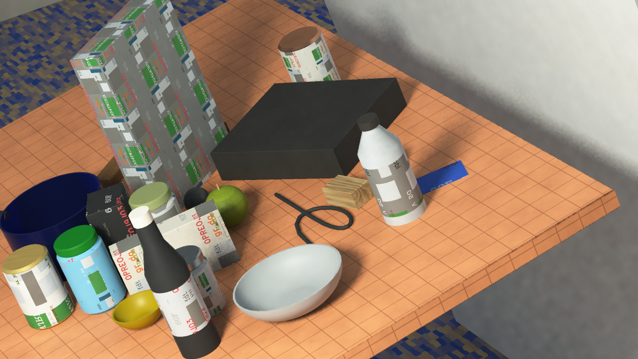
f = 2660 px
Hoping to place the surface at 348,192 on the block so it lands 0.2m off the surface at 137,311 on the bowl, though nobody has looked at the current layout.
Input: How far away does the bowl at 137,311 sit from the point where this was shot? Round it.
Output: About 3.9m from the camera.
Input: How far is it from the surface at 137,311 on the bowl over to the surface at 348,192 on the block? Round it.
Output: ~0.4m
